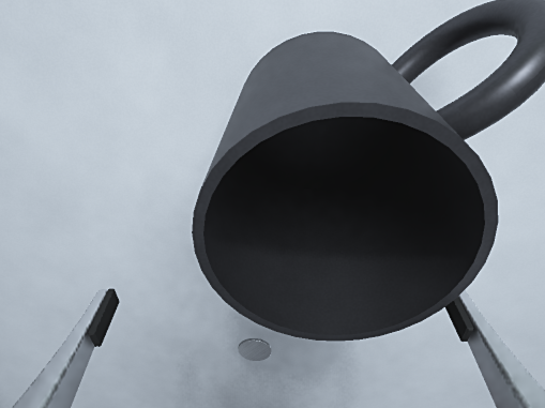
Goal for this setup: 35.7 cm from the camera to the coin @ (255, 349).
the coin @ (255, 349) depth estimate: 26.6 cm
